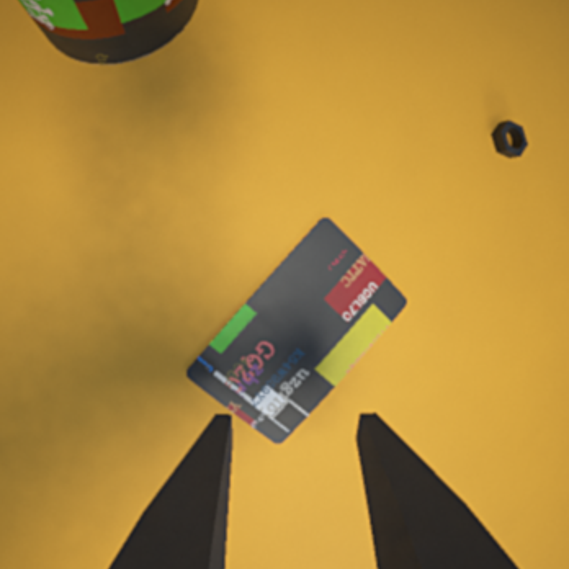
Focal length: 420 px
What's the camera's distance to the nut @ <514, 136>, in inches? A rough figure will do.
7
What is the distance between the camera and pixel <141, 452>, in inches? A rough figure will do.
6
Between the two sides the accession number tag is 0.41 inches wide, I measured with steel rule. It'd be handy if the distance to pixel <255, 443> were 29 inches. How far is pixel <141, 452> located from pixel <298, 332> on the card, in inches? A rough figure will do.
3
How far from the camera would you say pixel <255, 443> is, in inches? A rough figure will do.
7
